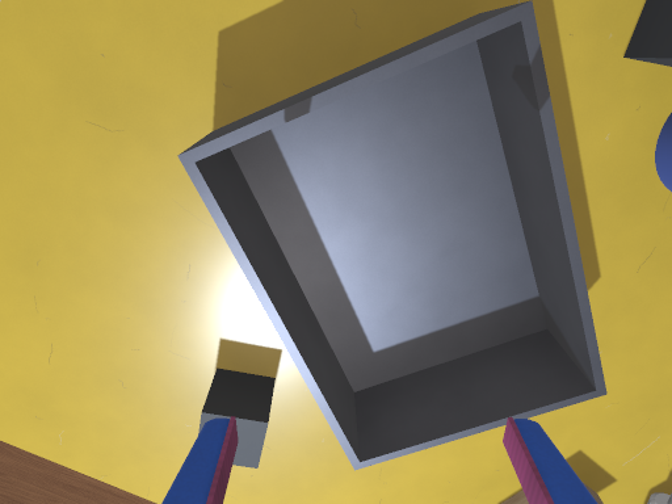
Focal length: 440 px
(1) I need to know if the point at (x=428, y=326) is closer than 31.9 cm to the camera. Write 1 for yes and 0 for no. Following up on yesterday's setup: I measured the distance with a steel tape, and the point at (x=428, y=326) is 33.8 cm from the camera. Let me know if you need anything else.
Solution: 0
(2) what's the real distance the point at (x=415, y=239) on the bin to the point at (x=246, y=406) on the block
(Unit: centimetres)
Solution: It comes to 17.6 cm.
